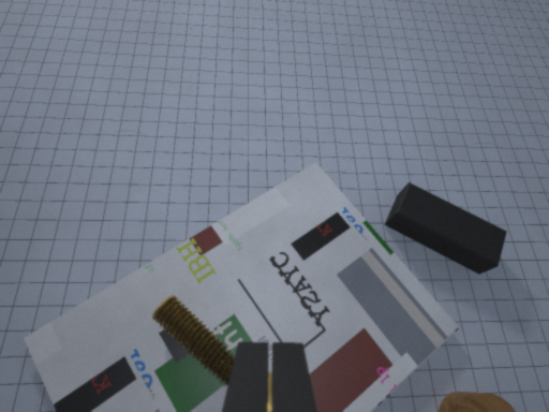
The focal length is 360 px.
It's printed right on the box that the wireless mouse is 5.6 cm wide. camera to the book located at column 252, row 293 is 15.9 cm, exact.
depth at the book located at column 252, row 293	15.9 cm
